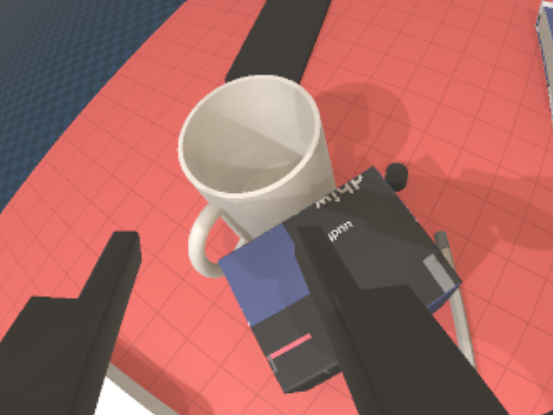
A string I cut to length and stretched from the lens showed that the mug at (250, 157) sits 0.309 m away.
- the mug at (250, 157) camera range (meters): 0.309
